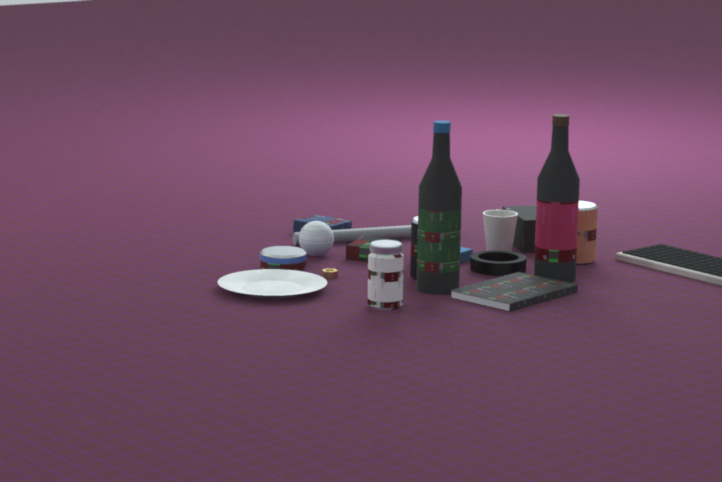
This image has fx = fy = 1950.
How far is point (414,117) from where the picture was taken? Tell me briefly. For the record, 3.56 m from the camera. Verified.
3.56 m, as you mentioned.
